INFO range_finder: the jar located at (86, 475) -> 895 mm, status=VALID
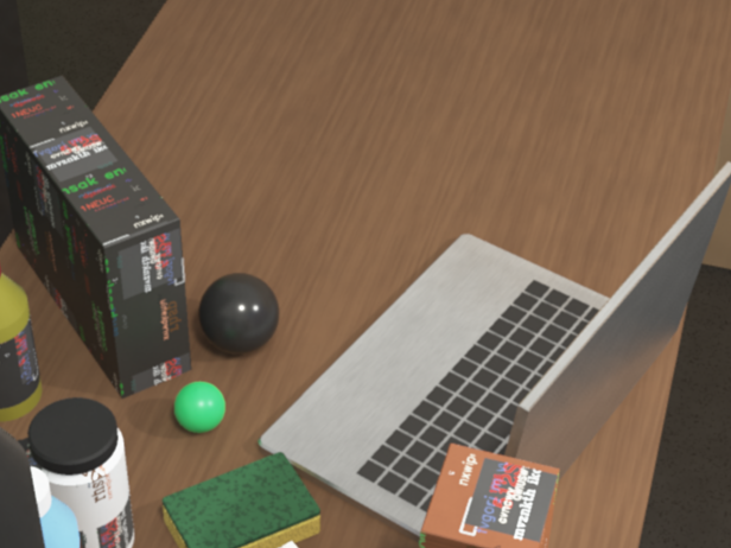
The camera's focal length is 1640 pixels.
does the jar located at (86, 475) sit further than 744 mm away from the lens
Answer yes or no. Yes
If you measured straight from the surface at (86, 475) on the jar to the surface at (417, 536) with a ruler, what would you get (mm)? 204 mm
